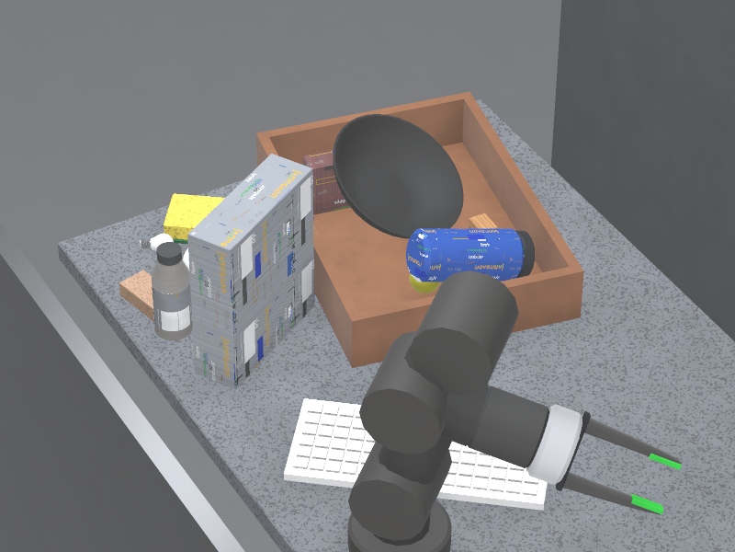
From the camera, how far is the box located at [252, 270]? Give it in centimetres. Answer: 290 centimeters.
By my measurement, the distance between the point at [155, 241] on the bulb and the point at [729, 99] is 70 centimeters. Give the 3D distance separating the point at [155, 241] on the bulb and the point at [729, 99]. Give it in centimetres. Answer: 70 centimeters.
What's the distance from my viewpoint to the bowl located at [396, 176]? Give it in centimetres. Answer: 298 centimeters.
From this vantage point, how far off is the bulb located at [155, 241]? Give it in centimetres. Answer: 294 centimeters.
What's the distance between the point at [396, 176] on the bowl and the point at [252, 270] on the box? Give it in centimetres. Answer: 34 centimeters.
